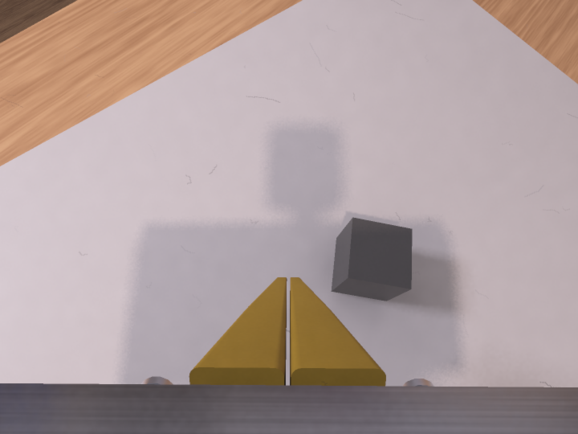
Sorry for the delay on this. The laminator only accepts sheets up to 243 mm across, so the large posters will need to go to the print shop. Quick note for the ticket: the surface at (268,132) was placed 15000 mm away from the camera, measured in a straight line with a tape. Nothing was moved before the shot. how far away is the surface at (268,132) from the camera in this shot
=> 15000 mm can't be right. It looks like about 231 mm.
